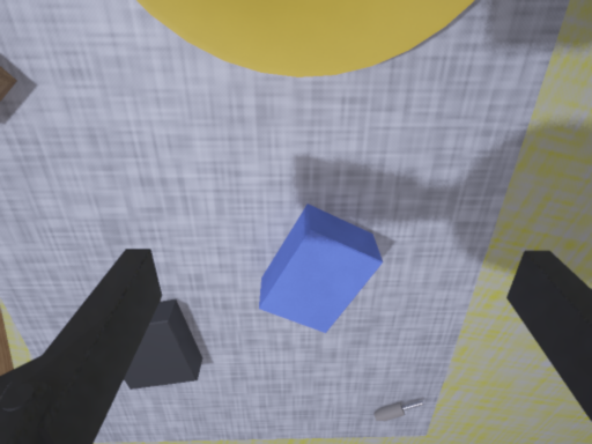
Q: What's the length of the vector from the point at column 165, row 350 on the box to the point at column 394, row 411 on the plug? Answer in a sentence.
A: The segment joining the point at column 165, row 350 on the box and the point at column 394, row 411 on the plug has a length of 7.5 in.
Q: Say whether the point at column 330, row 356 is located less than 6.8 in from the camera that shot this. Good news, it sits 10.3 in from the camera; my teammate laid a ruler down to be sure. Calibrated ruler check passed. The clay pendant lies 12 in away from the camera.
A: No.
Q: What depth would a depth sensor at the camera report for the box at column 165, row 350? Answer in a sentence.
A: The distance between the lens and the box at column 165, row 350 is 8.9 in.
